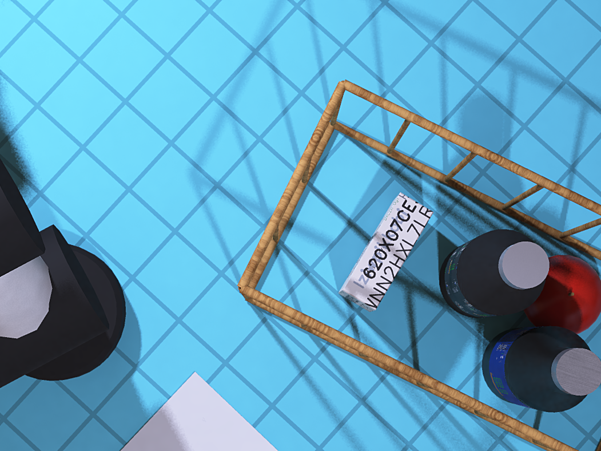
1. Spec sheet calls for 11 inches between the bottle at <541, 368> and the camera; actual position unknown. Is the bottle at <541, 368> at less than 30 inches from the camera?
no
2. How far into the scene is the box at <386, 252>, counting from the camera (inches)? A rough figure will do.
44
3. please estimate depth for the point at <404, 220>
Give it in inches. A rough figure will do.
44
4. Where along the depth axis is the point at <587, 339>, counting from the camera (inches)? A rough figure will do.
46
